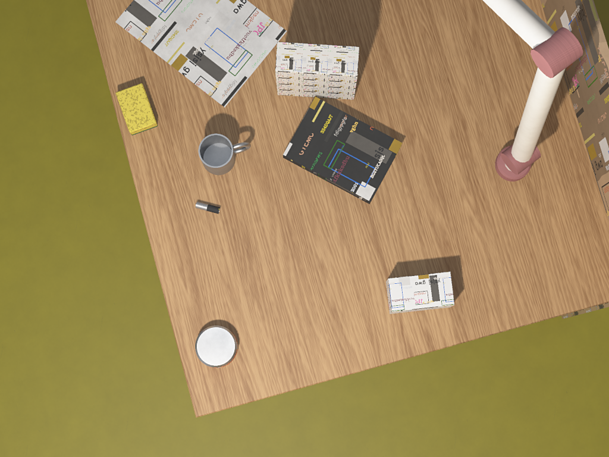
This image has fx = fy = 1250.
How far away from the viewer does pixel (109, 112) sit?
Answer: 3.36 m.
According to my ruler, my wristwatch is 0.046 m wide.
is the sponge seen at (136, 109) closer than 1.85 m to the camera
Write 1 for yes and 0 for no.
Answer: 0
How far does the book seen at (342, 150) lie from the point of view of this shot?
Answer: 2.58 m.
